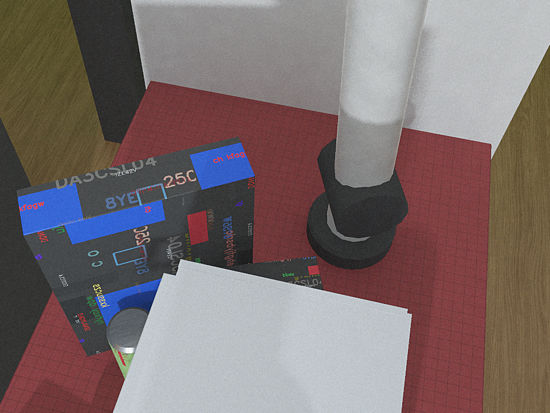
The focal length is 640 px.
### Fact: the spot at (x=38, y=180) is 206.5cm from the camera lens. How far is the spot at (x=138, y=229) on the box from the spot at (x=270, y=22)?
43.9cm.

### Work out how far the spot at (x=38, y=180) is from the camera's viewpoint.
206.5cm.

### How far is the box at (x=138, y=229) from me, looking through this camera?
61.3cm.

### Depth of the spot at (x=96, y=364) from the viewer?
79.1cm.

